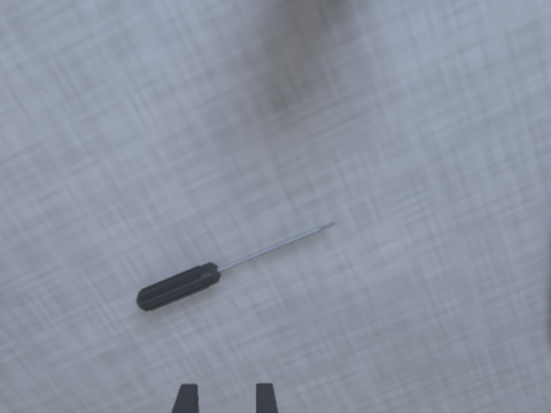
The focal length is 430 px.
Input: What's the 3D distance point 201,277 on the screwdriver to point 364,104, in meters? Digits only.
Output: 0.142
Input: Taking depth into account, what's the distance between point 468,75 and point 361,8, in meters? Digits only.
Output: 0.073
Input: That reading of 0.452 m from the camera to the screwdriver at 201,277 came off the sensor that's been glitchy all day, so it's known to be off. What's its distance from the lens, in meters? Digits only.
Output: 0.267
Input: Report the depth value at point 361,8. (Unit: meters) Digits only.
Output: 0.236
